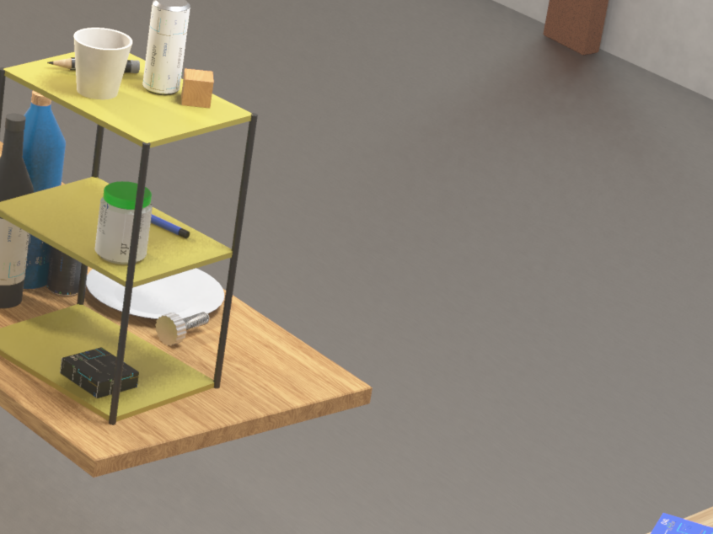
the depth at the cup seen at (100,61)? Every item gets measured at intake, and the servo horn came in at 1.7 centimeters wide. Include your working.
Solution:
Real size ≈ 7.1 cm
Edges: (75, 63), (125, 63)
Size in the image = 125 − 75 = 50 px
Focal length ≈ 3030 px
Distance from the camera = focal length × real size / size in the image = 3030 × 7.1 / 50 = 430.3 cm
